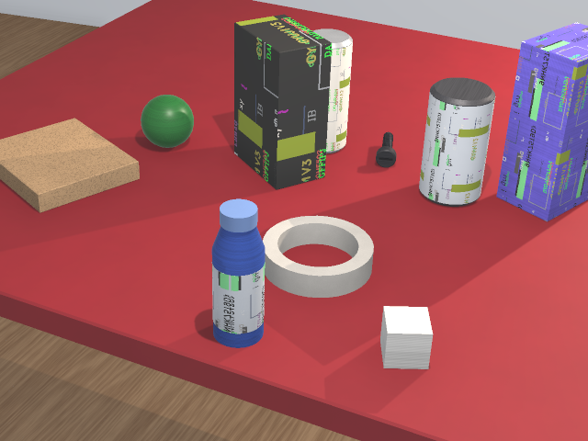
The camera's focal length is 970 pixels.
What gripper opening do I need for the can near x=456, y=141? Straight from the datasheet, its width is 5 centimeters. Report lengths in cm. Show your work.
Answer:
Real size = 5.0 cm (from the question)
So the width is 5.0 cm.
